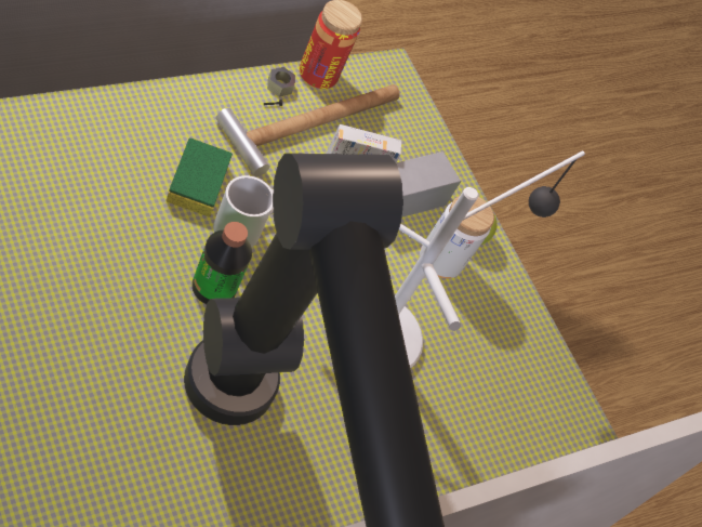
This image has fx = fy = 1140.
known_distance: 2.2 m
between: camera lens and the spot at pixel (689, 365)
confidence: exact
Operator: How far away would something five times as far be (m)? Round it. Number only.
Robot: 11
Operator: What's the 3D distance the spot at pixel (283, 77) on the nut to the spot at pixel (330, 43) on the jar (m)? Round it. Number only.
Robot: 0.09
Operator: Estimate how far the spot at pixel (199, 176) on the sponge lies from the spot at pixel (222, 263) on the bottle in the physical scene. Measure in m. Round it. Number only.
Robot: 0.17
